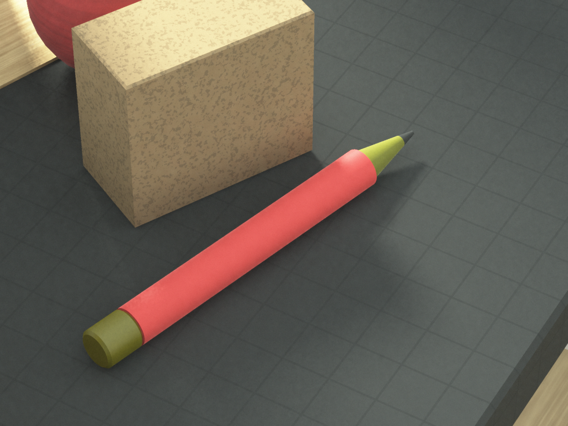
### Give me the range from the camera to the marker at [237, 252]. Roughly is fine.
70 cm.

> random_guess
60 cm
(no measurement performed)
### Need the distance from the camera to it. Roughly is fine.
70 cm.

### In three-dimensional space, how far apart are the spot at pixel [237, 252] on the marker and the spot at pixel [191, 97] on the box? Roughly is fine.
5 cm.

